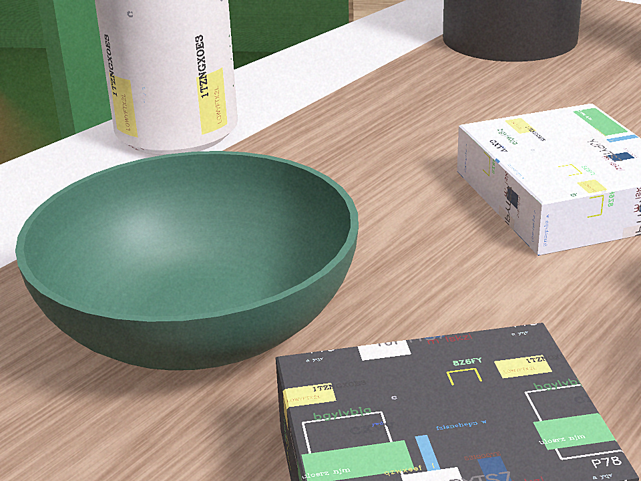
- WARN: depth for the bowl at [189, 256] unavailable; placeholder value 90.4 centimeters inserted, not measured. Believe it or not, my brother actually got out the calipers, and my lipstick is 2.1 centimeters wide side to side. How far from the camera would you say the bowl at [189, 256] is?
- 44.5 centimeters
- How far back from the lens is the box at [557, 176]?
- 45.6 centimeters
